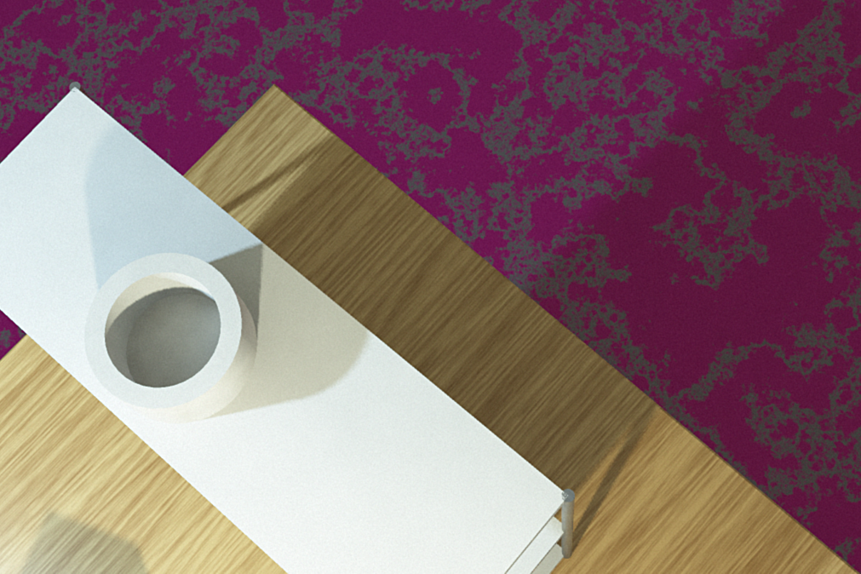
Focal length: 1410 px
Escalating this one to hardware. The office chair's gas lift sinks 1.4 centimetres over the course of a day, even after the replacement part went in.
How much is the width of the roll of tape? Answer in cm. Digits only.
11
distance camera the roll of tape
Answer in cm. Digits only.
93
